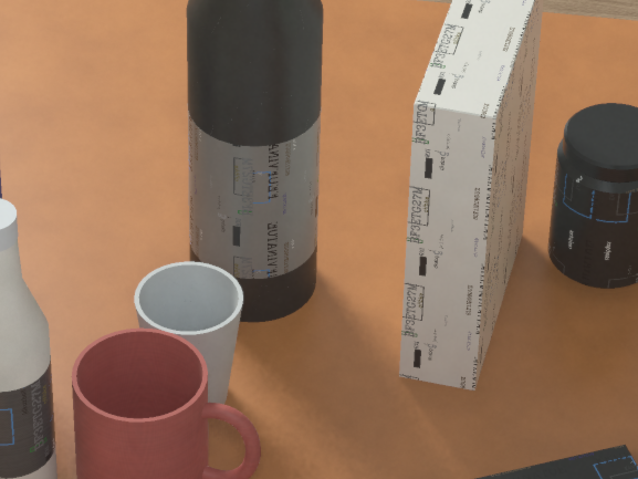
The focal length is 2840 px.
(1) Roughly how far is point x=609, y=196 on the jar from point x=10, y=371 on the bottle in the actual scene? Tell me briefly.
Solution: Roughly 1.5 feet.
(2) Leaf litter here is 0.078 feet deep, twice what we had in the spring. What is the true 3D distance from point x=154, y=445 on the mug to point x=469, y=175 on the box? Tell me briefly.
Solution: ~0.8 feet
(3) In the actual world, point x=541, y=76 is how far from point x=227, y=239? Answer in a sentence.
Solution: It's about 1.2 feet.
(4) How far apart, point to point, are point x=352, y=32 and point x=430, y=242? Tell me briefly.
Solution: Roughly 1.3 feet.
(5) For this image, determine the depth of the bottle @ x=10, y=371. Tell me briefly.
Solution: 5.6 feet or so.
